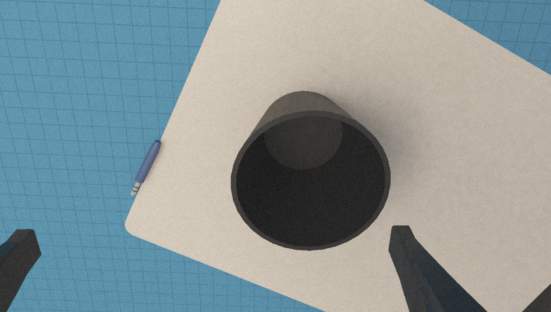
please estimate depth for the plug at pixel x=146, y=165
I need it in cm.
30.5 cm
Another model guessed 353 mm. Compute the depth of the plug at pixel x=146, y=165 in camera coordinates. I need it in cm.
30.5 cm
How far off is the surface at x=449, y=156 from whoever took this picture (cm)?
30.9 cm
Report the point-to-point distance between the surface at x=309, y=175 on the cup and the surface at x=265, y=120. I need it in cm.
8.6 cm
